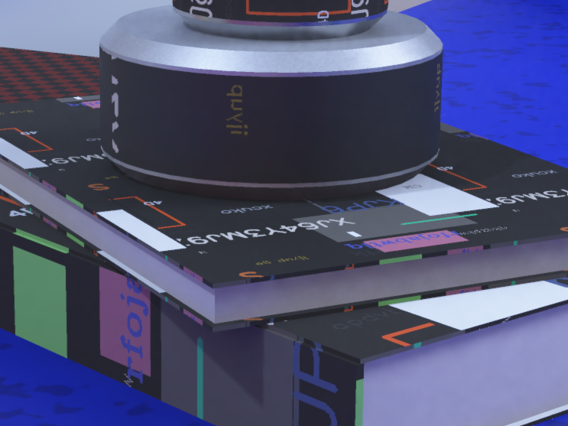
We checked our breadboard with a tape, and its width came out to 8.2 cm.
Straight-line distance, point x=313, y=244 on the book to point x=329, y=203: 3.4 cm.
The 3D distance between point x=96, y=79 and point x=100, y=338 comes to 488.5 cm.
